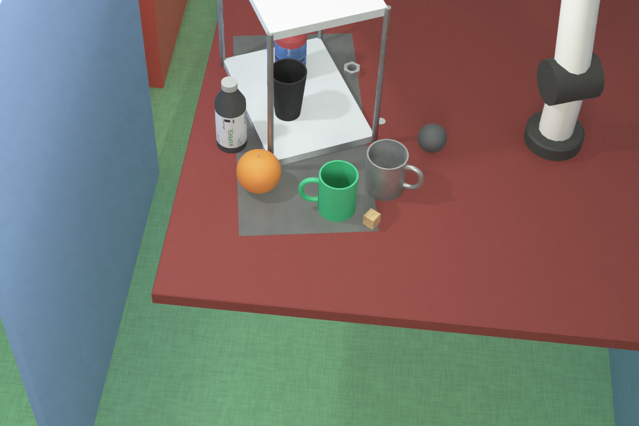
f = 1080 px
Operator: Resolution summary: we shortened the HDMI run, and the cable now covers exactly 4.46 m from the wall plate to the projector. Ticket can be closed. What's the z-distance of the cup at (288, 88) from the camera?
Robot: 2.04 m
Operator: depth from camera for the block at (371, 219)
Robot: 1.96 m
